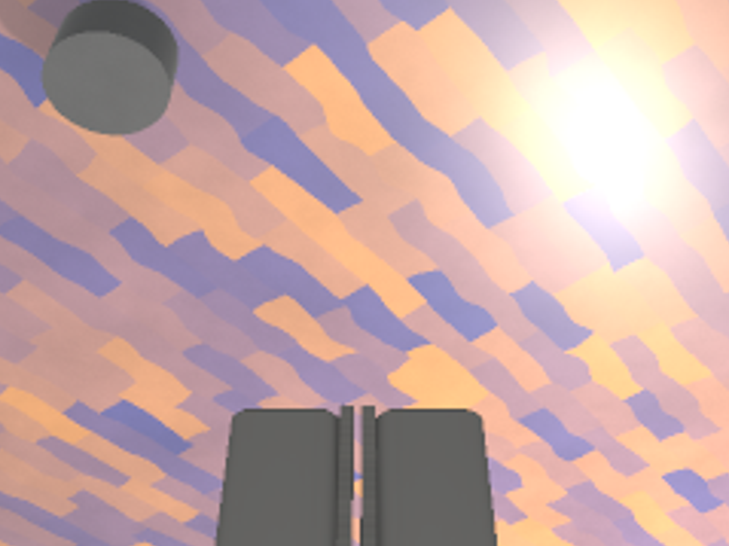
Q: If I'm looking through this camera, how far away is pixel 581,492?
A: Around 57 cm
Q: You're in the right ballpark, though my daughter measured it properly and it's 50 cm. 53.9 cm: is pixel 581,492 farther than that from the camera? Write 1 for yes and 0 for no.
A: 0
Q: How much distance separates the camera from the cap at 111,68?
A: Around 27 cm
